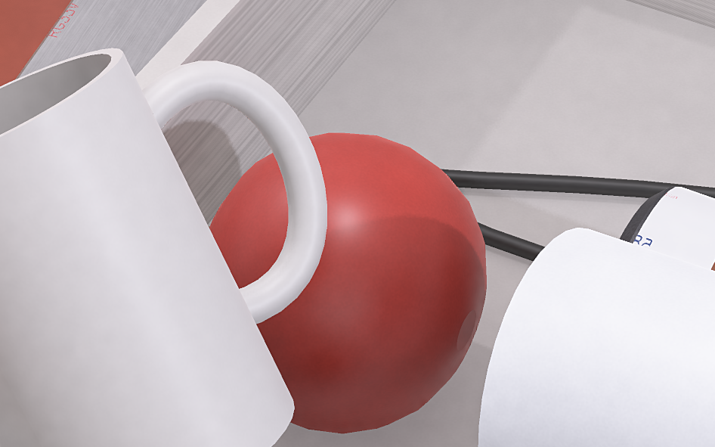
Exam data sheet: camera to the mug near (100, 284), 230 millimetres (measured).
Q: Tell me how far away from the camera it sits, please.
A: It's 230 millimetres.
